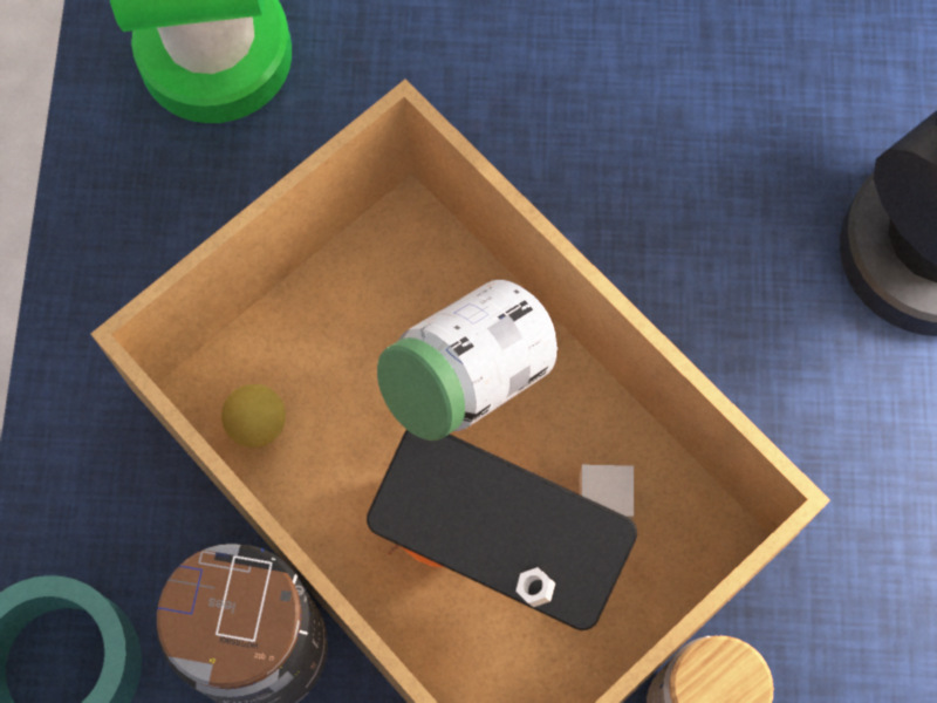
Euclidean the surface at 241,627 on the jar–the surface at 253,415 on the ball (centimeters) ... 18.2
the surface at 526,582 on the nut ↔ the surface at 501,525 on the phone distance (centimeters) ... 3.8
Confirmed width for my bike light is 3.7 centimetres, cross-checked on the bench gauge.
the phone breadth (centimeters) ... 7.5
